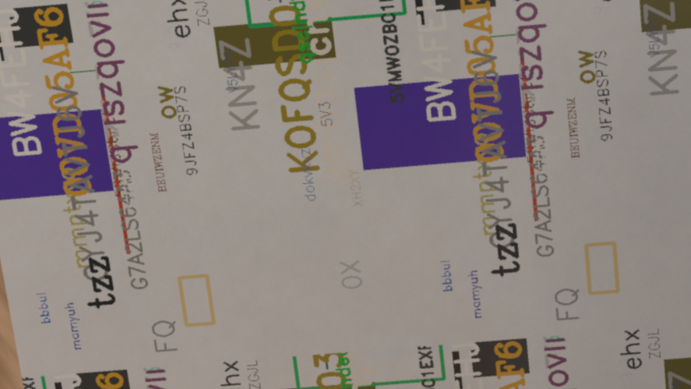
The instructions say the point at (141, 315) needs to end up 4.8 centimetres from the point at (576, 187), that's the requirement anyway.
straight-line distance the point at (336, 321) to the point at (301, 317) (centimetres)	0.8
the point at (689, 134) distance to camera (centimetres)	63.8
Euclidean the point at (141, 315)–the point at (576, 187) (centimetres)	10.3
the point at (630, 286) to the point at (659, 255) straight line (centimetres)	1
